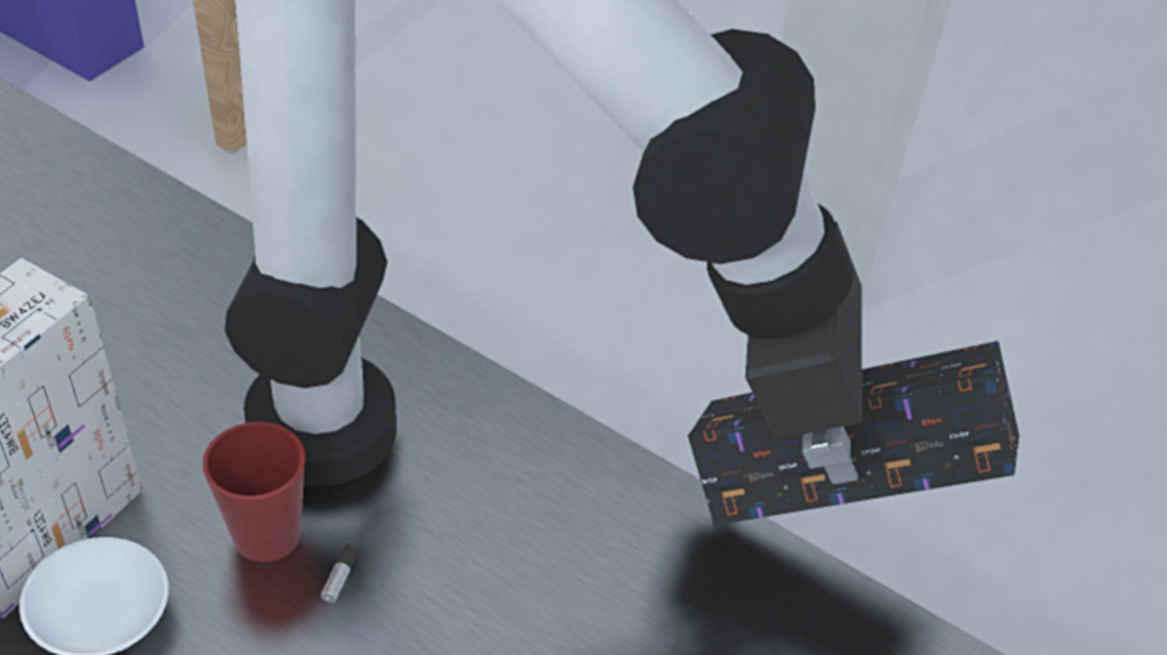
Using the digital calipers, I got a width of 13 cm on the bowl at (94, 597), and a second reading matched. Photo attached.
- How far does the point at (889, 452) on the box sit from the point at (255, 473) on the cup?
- 56.7 cm
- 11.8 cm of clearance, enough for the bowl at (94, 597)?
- No
